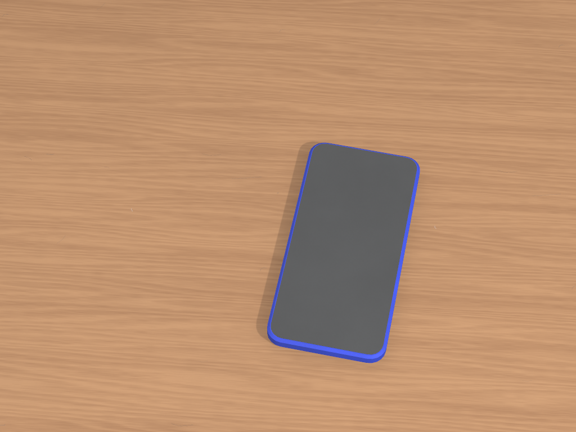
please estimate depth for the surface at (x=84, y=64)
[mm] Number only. 944
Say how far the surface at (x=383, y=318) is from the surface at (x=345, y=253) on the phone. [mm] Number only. 49
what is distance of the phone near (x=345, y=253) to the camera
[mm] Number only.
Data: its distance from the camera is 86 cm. 860
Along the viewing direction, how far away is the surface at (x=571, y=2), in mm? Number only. 980
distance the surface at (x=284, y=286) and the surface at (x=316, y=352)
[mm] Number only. 44
